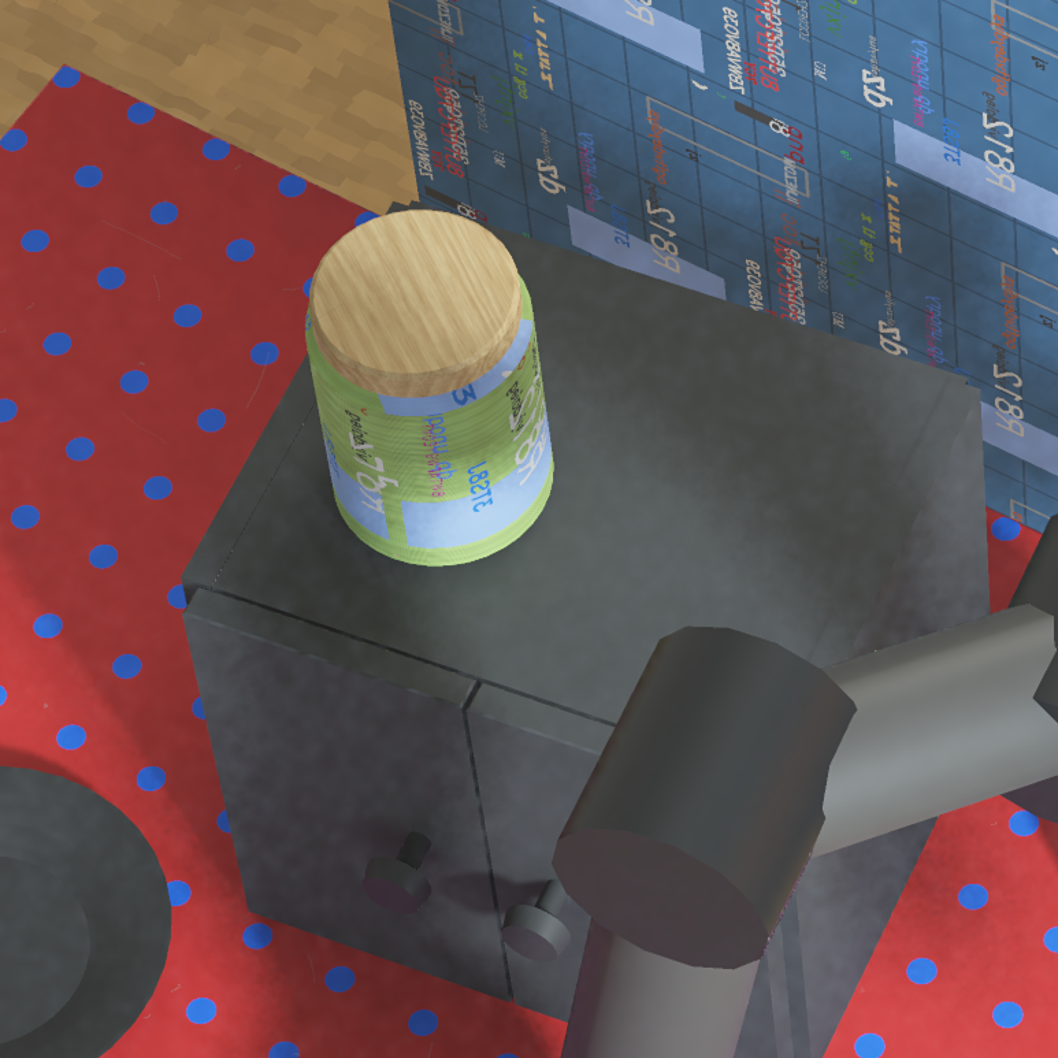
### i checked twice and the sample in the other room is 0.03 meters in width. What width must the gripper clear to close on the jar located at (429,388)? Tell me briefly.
Something like 0.08 meters.

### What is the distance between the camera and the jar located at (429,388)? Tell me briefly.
The camera is 2.52 meters from the jar located at (429,388).

